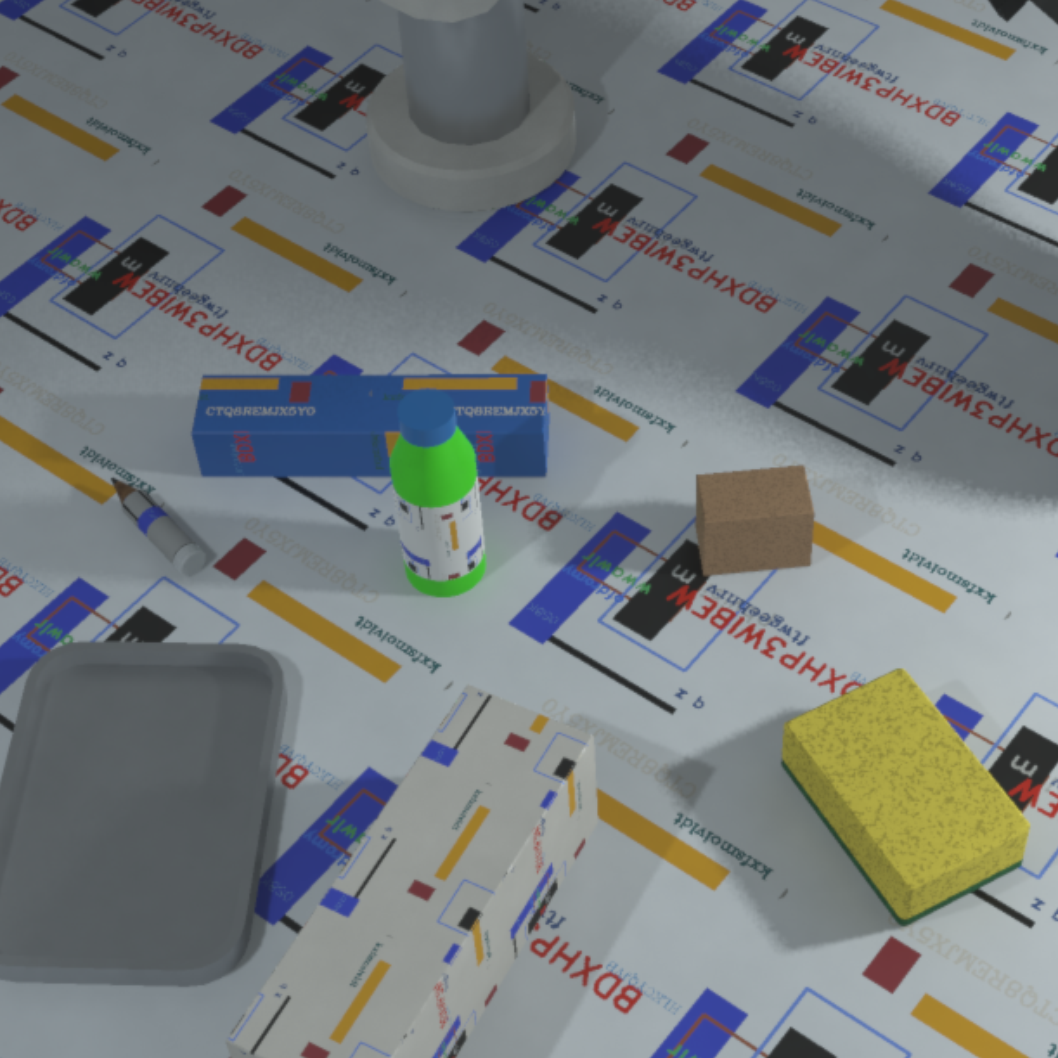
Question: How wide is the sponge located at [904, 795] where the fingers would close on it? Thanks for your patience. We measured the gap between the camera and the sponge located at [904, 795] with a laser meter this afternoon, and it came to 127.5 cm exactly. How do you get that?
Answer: Depth = 127.5 cm (given)
Edges: (839, 841), (967, 746)
Size in pixels = √((967 - 839)² + (841 - 746)²) = 159 px
Focal length ≈ 2220 px
True size = depth · size in pixels / focal length = 127.5 · 159 / 2220 = 9.1 cm
